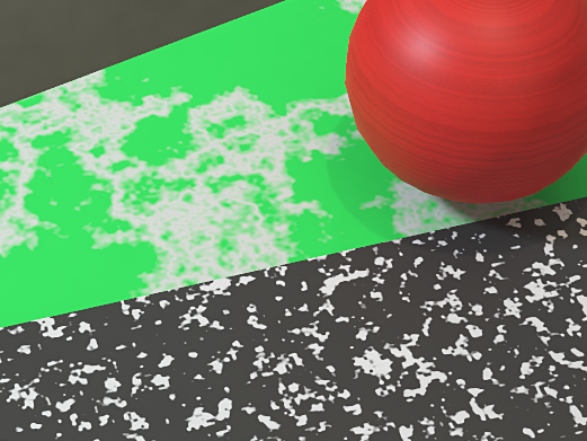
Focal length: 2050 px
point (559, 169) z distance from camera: 514 mm.
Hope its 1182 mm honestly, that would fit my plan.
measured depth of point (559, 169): 514 mm.
